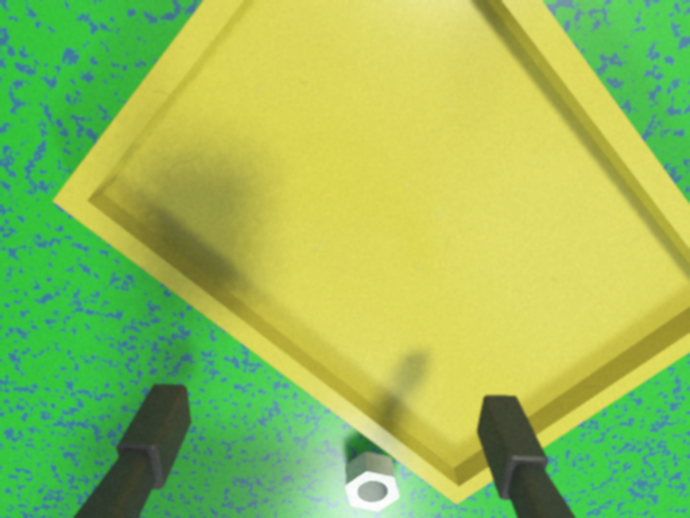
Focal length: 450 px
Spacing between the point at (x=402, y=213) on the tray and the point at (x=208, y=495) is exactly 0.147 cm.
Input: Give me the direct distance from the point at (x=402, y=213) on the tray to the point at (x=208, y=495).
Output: It looks closer to 0.147 m, so I'd double-check that 0.147 cm.
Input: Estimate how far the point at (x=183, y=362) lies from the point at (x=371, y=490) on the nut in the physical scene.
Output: Around 0.093 m.
